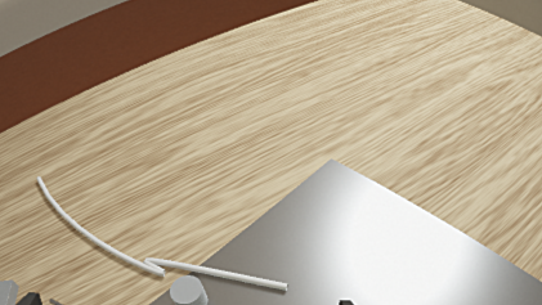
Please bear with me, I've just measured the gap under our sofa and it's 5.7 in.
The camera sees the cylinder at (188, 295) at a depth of 14.4 in.
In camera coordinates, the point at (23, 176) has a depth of 22.3 in.
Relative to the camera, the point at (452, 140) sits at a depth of 20.8 in.
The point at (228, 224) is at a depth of 18.1 in.
